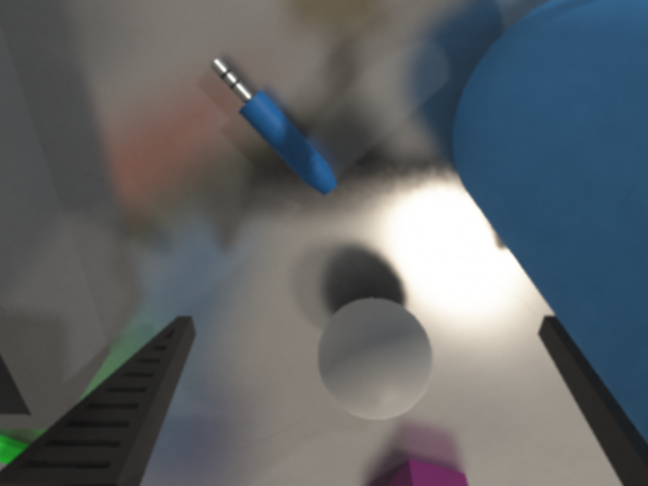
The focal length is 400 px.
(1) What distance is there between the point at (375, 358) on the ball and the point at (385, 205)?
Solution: 1.9 inches
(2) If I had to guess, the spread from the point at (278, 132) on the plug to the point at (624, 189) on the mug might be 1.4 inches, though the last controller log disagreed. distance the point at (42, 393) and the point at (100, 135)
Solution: 3.3 inches
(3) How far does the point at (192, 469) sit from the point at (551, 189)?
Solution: 8.7 inches
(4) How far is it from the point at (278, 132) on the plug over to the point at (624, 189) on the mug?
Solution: 3.3 inches
